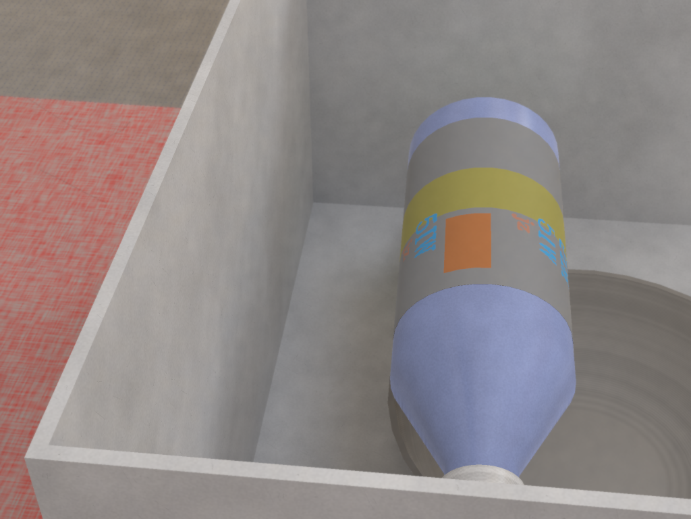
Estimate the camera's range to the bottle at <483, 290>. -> 38.2 cm
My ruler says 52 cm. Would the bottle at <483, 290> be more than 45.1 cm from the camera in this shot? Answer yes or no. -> yes
